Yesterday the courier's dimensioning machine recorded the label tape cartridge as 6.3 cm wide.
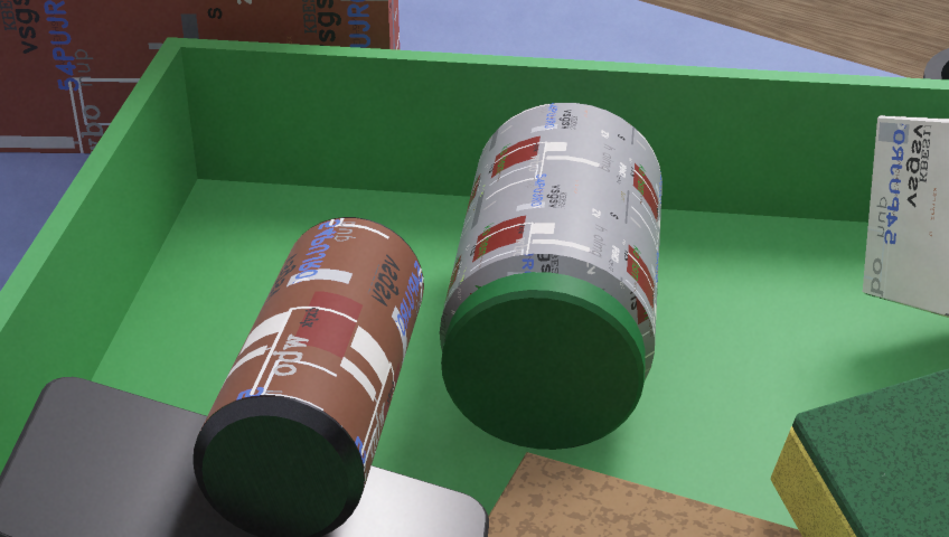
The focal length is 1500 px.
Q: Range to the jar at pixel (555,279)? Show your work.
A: True size ~ 7.8 cm
Opposite edges: (452, 271), (657, 280)
Apparent size = sqrt((657 - 452)**2 + (280 - 271)**2) = 205 px
Depth = focal length * true size / apparent size = 1500 * 7.8 / 205 = 57.1 cm
